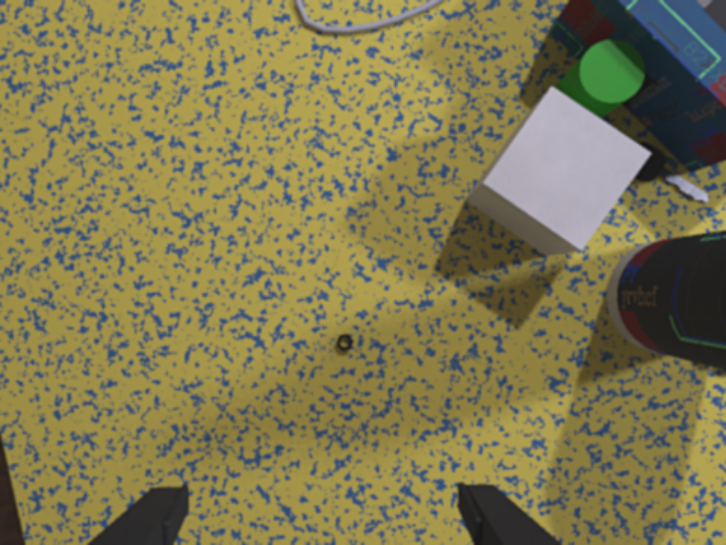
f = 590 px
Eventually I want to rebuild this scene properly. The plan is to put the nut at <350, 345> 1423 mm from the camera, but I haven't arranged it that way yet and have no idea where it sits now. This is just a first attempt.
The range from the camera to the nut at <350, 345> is 361 mm.
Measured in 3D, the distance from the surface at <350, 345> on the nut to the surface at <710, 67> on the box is 241 mm.
